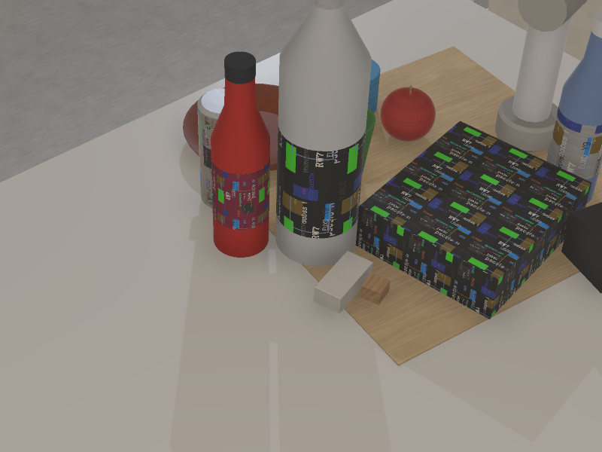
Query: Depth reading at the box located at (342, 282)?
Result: Approx. 1156 mm
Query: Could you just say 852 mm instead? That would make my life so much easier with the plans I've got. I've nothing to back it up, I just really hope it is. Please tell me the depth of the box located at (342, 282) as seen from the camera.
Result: Approx. 1156 mm
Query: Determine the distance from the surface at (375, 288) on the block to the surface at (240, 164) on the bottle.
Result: Approx. 187 mm
